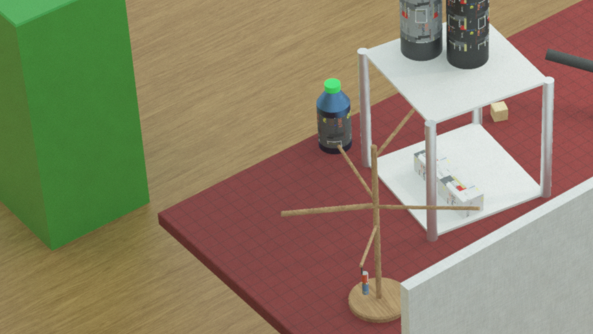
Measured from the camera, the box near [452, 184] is 3.95 meters away.
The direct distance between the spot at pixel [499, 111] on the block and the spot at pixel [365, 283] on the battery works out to 0.75 meters.
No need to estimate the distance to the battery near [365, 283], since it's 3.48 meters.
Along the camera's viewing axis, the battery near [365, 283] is 3.48 meters out.
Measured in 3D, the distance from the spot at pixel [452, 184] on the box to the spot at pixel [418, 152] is 0.11 meters.
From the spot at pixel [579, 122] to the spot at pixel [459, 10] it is 0.48 meters.
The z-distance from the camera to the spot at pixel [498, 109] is 4.11 meters.
